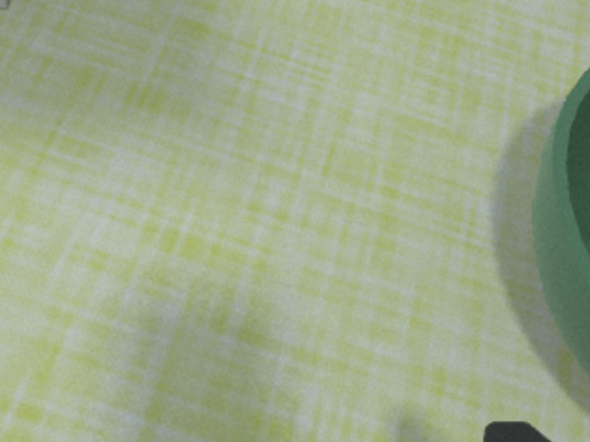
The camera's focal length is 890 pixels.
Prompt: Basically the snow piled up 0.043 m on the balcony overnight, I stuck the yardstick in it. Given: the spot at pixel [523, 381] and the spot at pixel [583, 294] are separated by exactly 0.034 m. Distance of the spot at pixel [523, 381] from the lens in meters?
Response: 0.168 m

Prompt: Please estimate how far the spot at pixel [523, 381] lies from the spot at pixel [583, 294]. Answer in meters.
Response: 0.034 m

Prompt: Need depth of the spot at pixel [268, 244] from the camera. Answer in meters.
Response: 0.169 m

